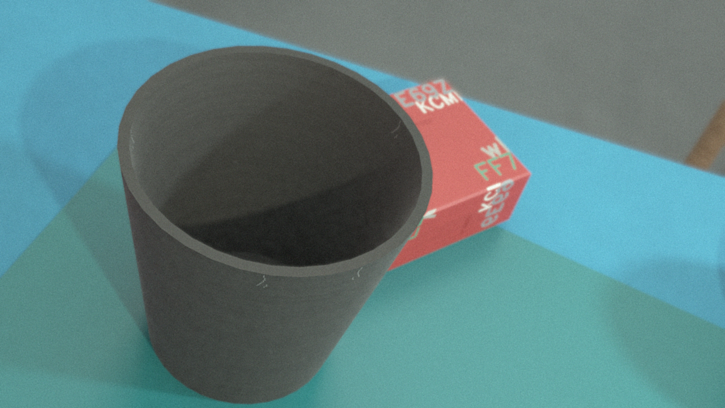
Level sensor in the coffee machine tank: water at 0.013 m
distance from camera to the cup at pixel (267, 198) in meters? 0.328 m.
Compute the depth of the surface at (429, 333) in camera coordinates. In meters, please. 0.341 m.
